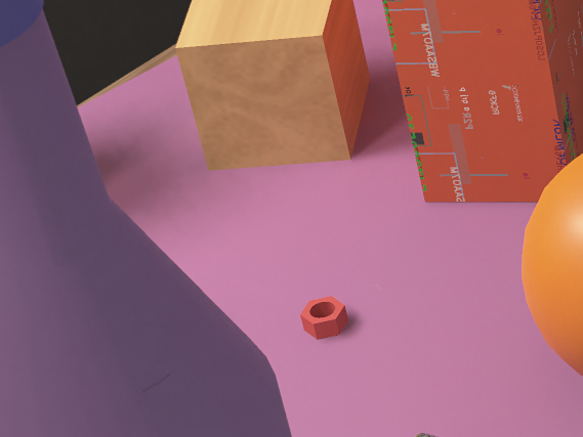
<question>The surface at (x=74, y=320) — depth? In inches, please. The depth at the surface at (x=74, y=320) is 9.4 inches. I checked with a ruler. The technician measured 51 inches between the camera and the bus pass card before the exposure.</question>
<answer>The stated value is 9.4 inches.</answer>
